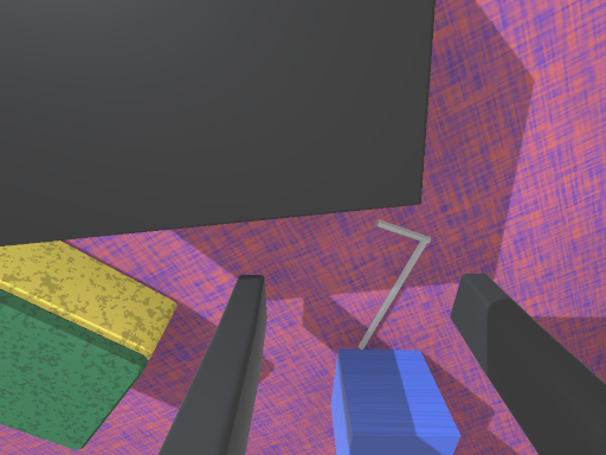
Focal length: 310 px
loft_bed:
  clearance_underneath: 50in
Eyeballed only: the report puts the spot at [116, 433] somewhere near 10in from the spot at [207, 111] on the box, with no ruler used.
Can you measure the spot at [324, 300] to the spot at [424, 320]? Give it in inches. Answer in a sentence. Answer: I'd say 1.9in.
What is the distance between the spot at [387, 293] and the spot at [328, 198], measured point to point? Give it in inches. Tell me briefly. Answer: 3.4in or so.
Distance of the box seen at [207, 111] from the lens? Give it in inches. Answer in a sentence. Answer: It's 2.2in away.
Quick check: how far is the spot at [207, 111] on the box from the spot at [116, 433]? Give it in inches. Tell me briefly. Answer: Close to 7.9in.
